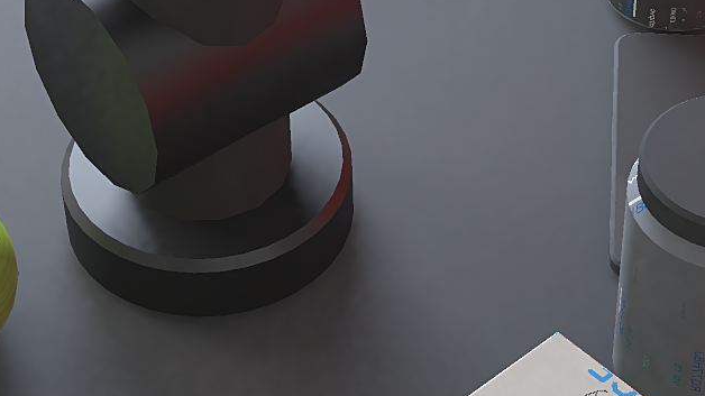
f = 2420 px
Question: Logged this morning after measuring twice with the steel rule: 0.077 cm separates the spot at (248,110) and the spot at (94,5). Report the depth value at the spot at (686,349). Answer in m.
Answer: Depth: 0.937 metres.

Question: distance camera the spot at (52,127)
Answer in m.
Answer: Roughly 1.113 metres.

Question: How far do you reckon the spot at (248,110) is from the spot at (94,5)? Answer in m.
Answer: 0.077 cm can't be right. It looks like about 0.077 metres.

